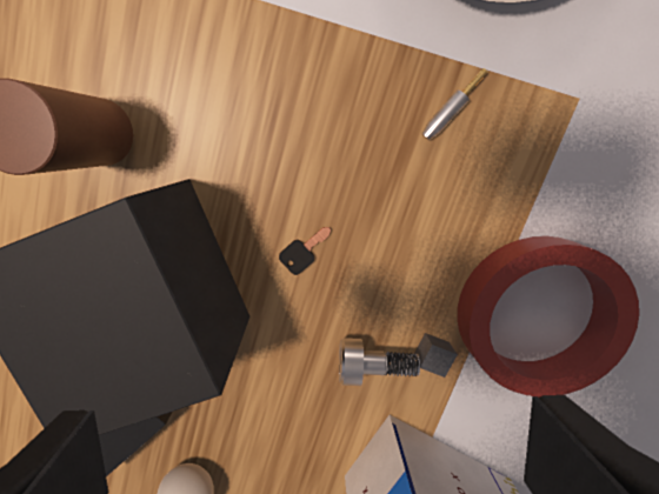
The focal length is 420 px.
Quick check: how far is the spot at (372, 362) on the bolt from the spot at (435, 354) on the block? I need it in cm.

4.2

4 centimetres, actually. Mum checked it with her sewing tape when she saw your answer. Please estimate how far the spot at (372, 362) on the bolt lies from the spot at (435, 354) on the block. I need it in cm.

4

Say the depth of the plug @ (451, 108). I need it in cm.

24.2

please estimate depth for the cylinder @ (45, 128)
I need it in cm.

16.9

